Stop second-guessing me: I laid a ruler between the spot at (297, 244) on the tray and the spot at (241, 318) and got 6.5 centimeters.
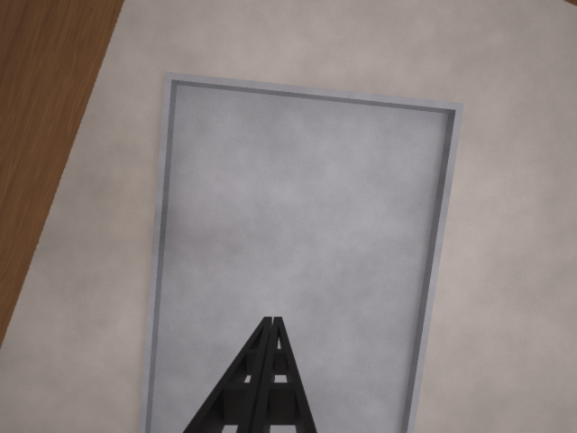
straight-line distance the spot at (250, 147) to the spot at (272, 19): 8.4 centimeters.
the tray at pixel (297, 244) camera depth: 18.8 centimeters.
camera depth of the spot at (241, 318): 19.2 centimeters.
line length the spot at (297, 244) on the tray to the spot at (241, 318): 6.5 centimeters.
